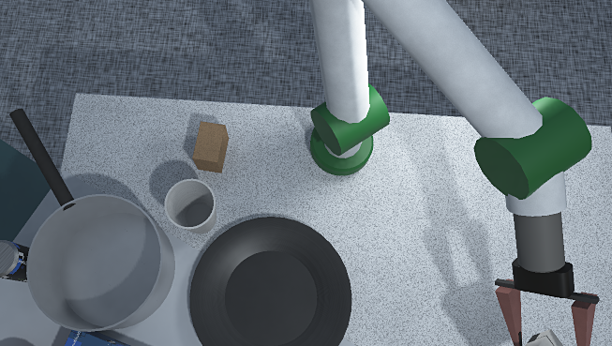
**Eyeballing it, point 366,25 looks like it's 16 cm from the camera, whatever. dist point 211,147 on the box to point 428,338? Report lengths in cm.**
46.7

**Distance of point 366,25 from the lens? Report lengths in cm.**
200.5

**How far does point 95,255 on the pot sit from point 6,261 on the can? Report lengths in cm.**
15.6

